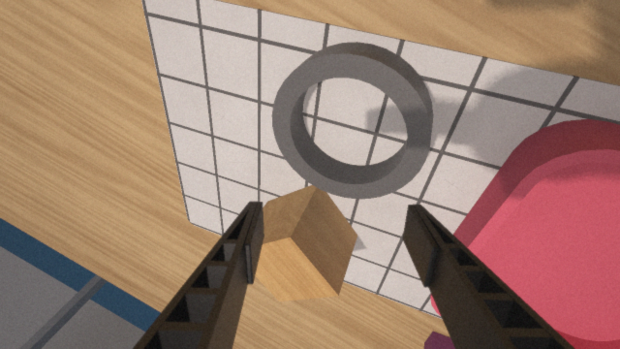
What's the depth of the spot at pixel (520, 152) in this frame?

Roughly 18.5 centimetres.

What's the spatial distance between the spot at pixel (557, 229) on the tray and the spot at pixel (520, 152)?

I'd say 7 centimetres.

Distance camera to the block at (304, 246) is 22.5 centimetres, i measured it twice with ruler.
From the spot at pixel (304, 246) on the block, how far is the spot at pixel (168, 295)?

I get 41.2 centimetres.

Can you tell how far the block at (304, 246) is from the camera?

I'll go with the given 22.5 centimetres.

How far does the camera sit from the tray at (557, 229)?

Depth: 21.1 centimetres.

